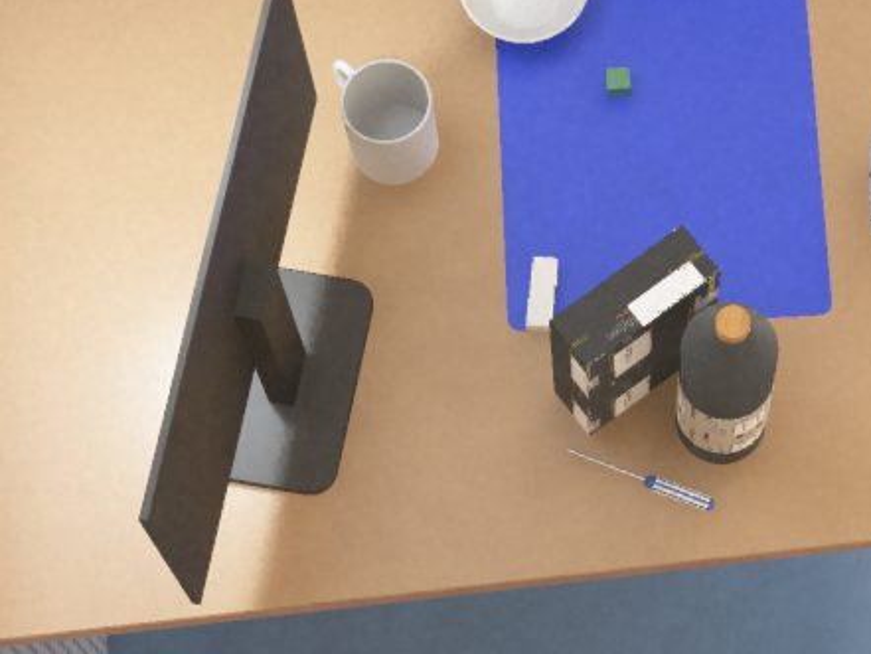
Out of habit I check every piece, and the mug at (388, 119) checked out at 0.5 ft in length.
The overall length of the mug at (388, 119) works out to 0.5 ft.
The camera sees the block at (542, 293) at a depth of 11.2 ft.
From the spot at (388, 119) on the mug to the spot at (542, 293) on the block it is 1 ft.
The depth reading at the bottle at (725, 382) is 10.1 ft.
